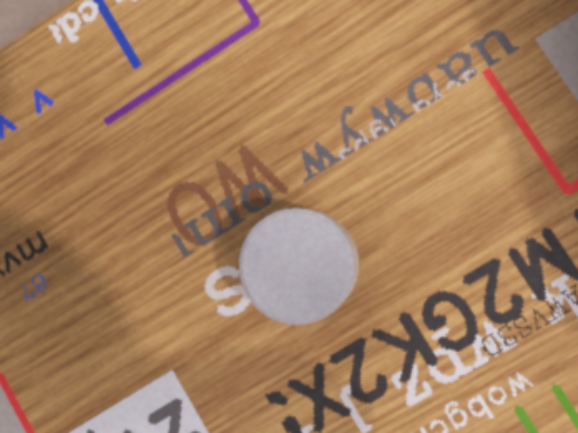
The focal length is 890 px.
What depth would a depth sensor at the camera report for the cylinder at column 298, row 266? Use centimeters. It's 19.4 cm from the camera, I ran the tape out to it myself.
19.4 cm
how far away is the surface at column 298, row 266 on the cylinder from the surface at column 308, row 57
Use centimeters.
approx. 5.3 cm
